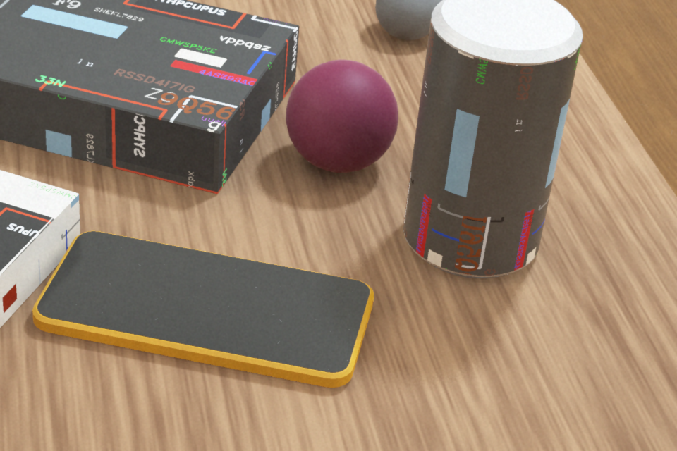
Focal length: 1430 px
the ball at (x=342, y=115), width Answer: about 2.2 inches
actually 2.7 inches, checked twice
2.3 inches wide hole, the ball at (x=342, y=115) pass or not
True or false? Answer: false
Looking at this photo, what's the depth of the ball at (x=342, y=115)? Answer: about 33.6 inches
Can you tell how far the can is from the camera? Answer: about 29.9 inches
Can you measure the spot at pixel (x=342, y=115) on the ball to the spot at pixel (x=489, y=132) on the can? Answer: about 4.8 inches
